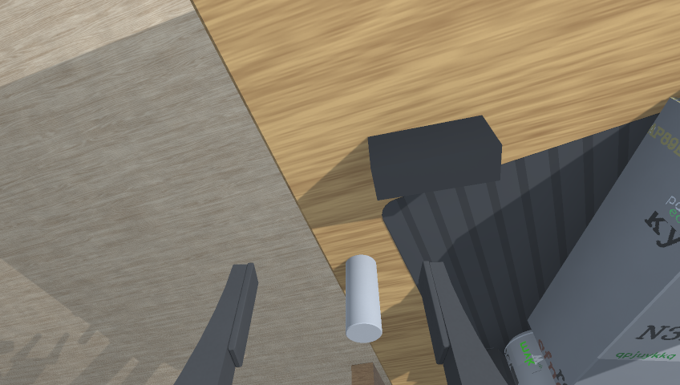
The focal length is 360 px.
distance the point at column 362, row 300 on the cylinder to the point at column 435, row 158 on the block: 9.8 cm
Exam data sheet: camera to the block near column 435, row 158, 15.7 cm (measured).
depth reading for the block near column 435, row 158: 15.7 cm
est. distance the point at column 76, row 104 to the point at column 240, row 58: 118.2 cm
